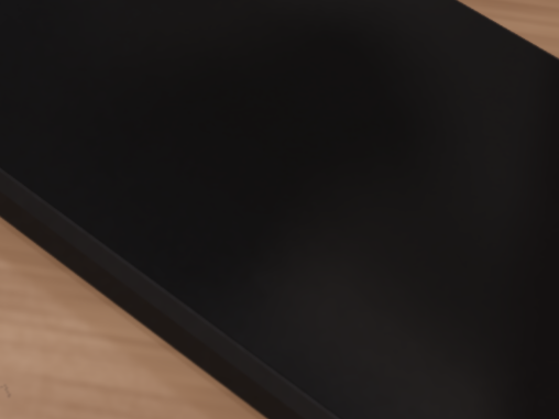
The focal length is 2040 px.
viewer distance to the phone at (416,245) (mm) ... 261
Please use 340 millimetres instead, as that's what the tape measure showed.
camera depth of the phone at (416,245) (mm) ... 340
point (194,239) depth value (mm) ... 340
